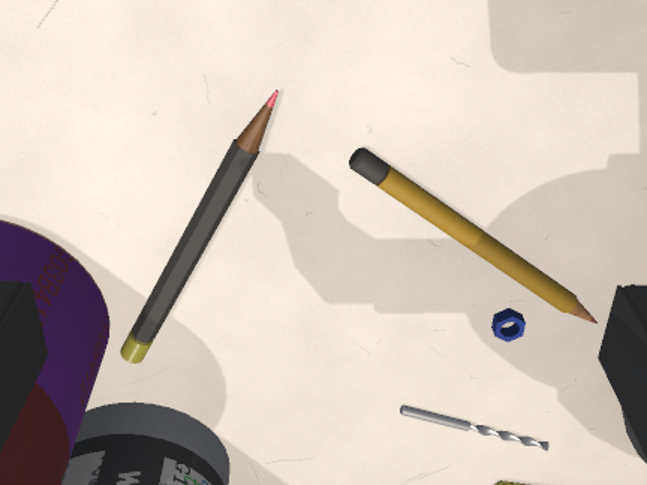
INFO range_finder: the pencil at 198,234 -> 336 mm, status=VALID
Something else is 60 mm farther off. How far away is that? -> 396 mm.
